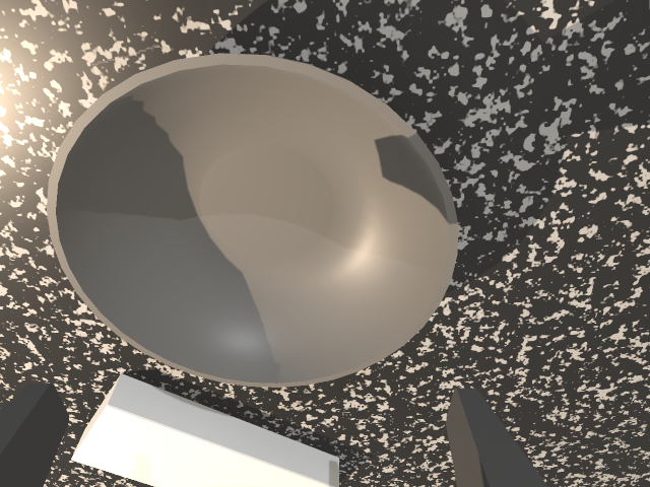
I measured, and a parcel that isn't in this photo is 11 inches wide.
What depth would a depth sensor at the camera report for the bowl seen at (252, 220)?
8.3 inches.
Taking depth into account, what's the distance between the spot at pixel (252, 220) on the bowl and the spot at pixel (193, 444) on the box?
6 inches.
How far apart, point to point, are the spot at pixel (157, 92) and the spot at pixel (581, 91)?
6 inches.
